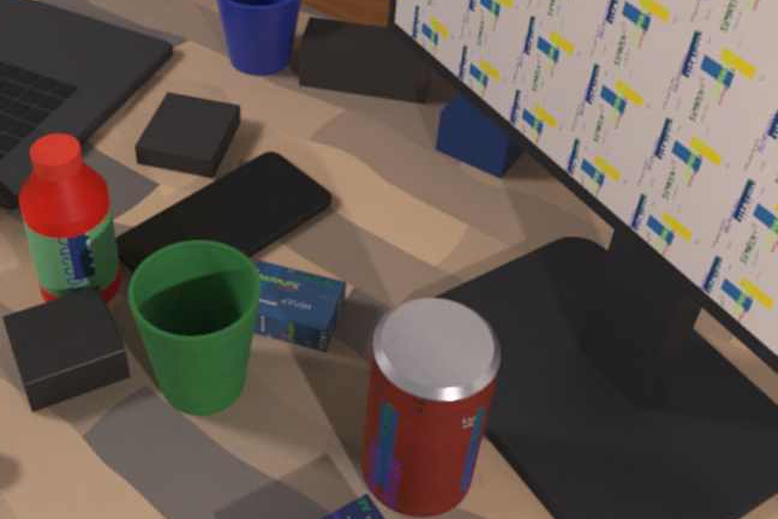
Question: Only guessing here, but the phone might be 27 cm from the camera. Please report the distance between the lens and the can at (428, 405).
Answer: 50.2 cm

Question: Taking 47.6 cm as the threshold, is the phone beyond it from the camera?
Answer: yes

